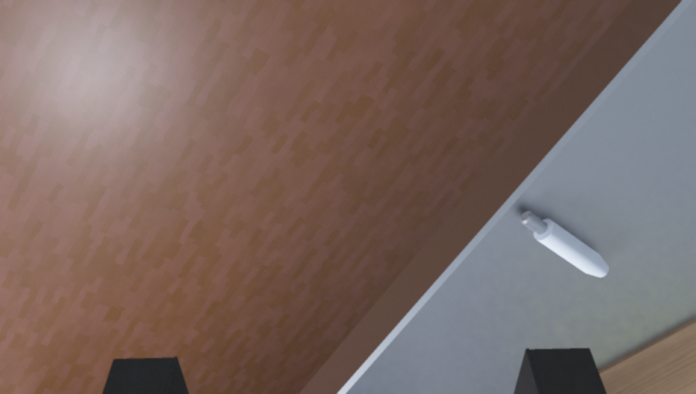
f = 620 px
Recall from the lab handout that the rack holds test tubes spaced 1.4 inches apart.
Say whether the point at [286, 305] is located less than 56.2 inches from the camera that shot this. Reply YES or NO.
YES
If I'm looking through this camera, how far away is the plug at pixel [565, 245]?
around 9.5 inches
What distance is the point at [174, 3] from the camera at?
around 35.1 inches
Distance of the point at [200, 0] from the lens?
around 35.2 inches
